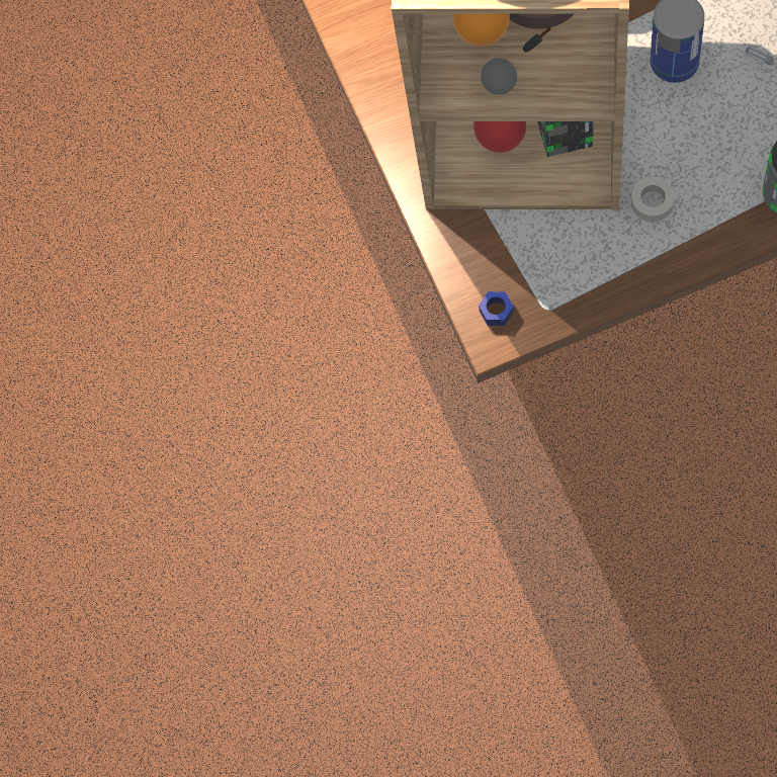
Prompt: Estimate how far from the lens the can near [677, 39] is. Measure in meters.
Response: 2.43 metres

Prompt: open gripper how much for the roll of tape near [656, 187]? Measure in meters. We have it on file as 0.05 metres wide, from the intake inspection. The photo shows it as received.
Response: 0.05 metres

